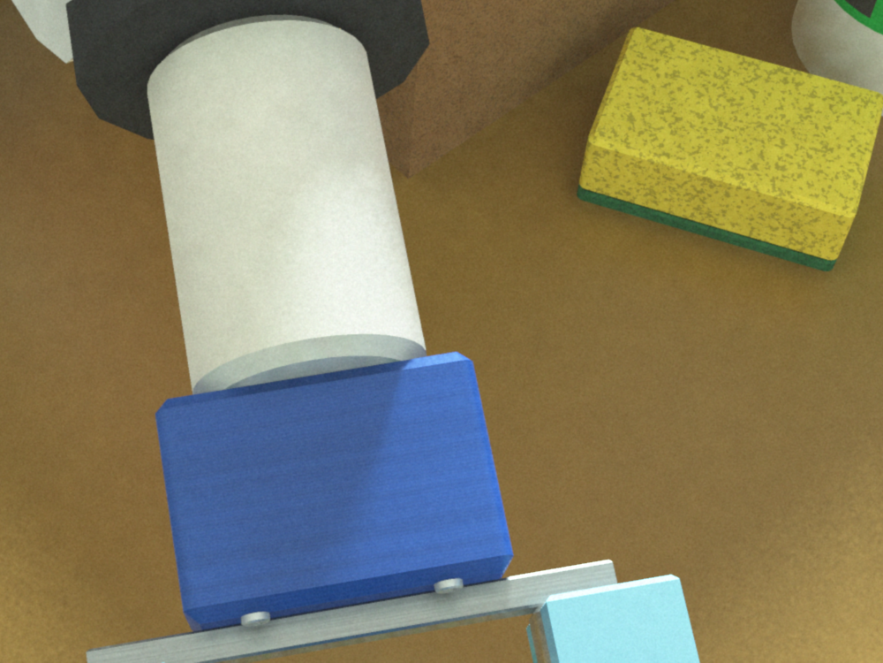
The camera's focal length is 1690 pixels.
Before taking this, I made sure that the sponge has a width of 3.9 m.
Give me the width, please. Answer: 3.9 m can't be right. It looks like about 3.9 inches.
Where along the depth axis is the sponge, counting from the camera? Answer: About 24.2 inches.
